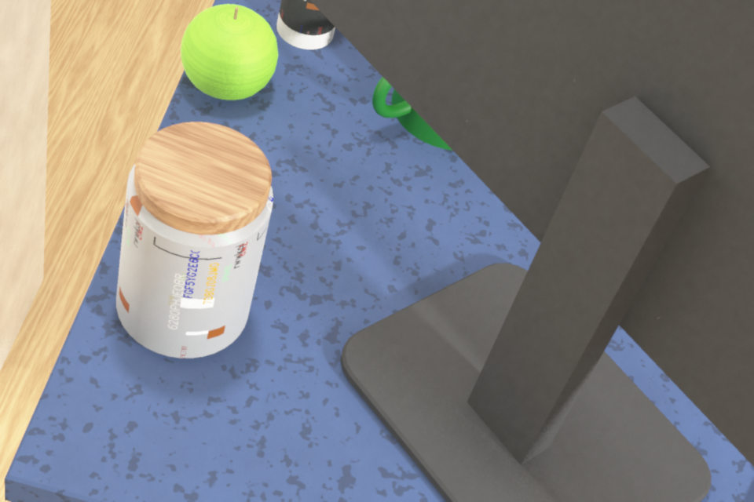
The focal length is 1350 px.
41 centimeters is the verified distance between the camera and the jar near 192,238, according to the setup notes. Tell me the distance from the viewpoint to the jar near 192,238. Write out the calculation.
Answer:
Distance from the camera: about 41.0 cm (your figure)
No estimate is needed, so the answer is 41.0 cm.
